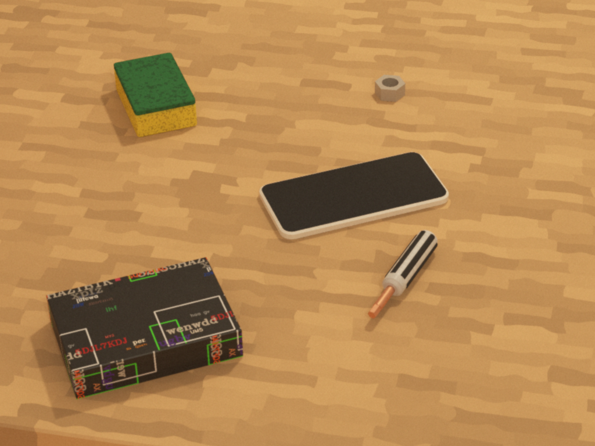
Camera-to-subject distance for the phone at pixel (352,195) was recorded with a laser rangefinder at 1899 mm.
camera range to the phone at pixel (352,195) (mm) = 1899
